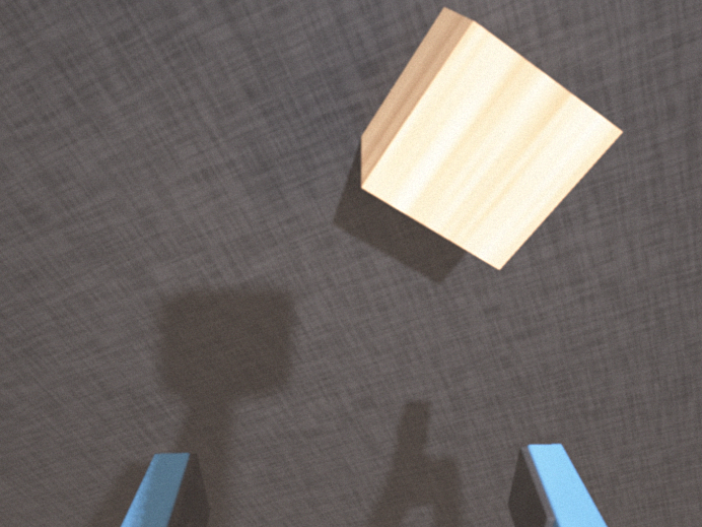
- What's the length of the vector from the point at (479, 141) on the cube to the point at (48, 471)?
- 24 cm
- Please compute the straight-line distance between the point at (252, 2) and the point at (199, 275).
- 9 cm
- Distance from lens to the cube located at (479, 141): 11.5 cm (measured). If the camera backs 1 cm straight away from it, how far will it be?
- 12.5 cm
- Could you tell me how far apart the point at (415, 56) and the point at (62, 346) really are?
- 16.7 cm
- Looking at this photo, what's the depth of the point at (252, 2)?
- 13.9 cm
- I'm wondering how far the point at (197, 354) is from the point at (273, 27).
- 12.2 cm
